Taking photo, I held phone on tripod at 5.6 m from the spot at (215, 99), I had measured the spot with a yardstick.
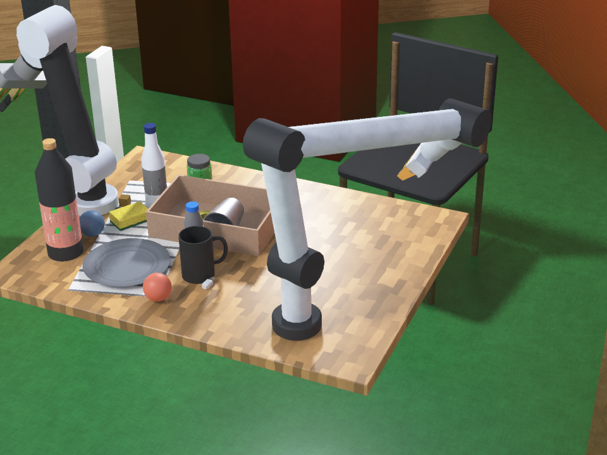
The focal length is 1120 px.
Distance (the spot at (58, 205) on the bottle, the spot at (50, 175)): 0.08 m.
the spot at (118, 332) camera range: 4.01 m.
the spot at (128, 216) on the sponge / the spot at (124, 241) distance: 0.09 m.
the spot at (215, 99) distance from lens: 5.6 m.
